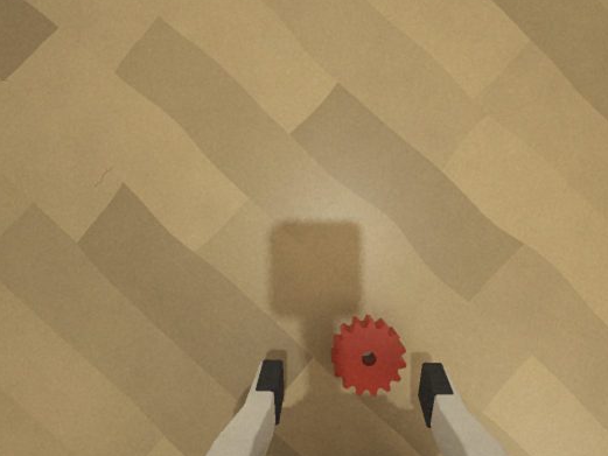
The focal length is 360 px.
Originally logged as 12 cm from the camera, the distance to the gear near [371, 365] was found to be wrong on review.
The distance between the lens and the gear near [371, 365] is 16 cm.
